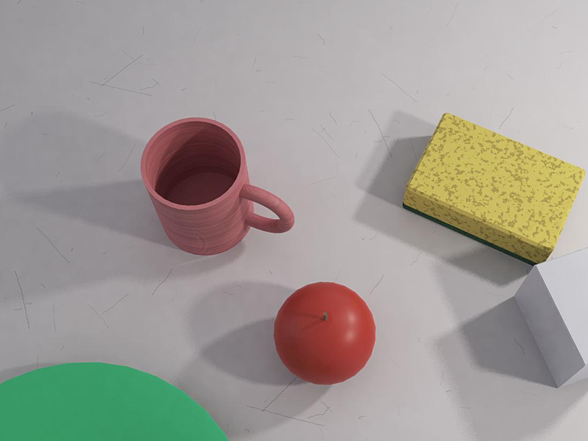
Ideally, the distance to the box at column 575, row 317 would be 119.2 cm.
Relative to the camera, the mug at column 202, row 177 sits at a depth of 61.8 cm.
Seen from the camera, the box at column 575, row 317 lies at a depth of 50.6 cm.
